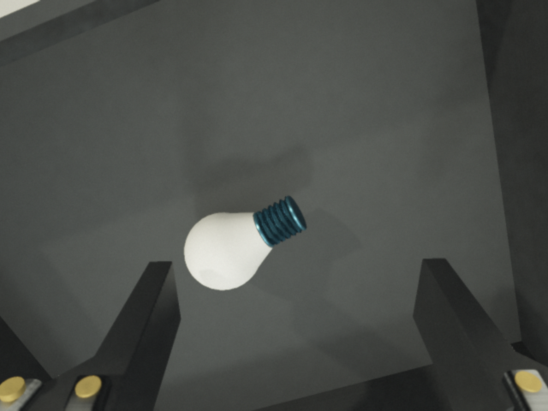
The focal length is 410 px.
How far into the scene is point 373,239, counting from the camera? ~163 millimetres
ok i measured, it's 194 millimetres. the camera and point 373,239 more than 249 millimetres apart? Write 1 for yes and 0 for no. 0
